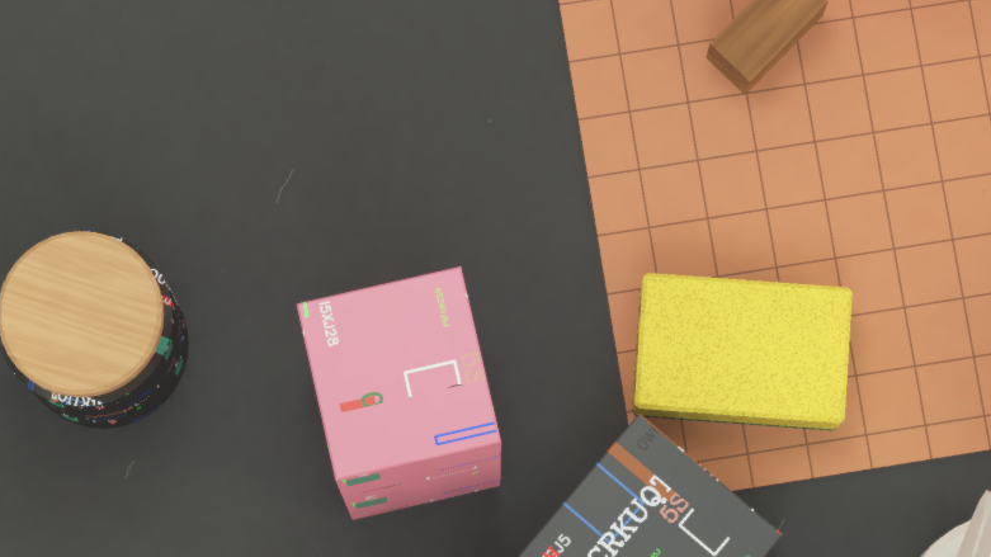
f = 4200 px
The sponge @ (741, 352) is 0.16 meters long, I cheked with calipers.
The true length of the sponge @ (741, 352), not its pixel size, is 0.16 meters.
